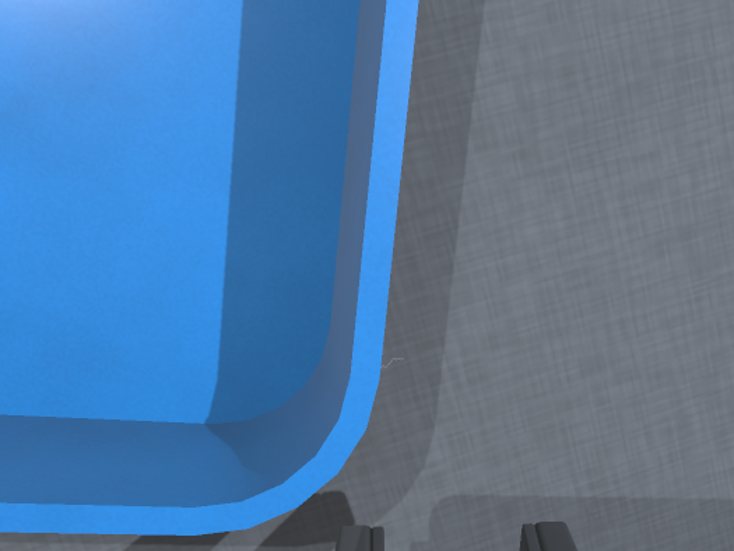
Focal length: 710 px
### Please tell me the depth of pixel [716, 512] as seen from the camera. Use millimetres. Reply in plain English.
Approximately 172 mm.

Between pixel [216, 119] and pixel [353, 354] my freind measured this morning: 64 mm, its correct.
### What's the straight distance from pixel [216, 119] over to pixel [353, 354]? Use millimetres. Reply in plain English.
From what you told me, 64 mm.

